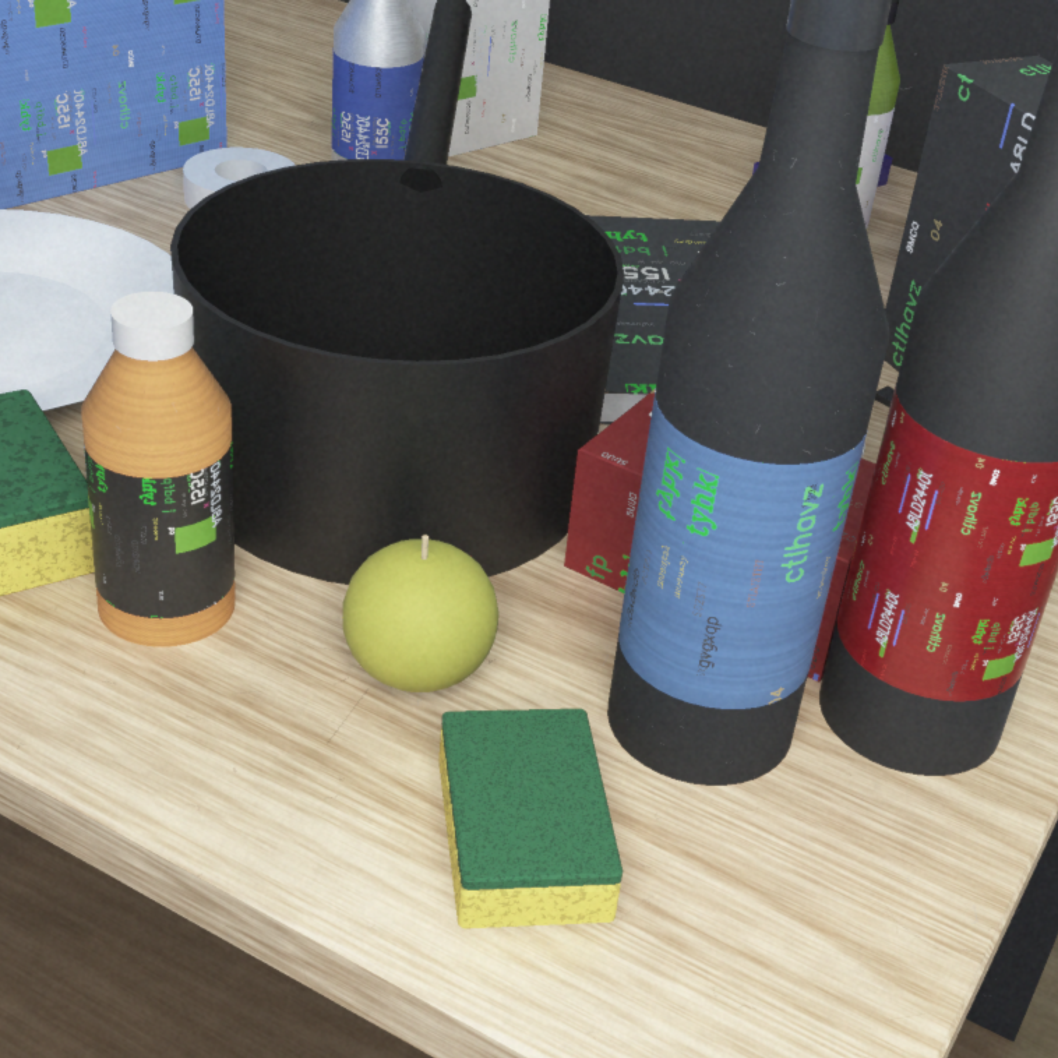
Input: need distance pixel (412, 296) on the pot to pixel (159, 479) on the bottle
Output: About 25.8 centimetres.
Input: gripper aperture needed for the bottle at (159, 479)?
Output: About 5.5 centimetres.
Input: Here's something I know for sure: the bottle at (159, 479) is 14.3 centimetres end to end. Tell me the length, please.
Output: 14.3 centimetres.
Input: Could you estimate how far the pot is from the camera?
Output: About 83.7 centimetres.
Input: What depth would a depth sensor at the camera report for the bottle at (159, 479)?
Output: About 61.8 centimetres.
